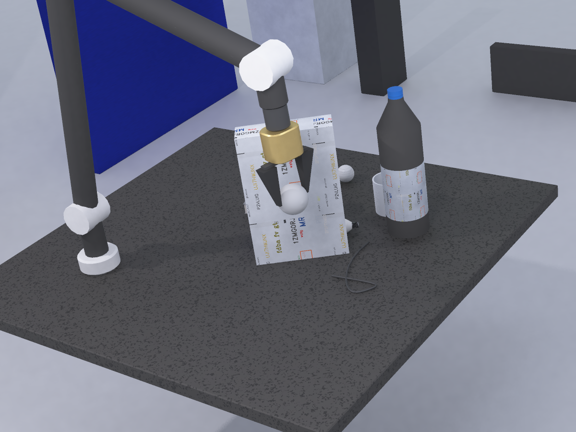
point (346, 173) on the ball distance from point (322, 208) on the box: 0.32 m
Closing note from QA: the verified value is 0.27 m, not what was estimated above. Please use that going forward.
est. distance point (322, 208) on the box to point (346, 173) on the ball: 0.27 m
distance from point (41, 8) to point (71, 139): 1.68 m
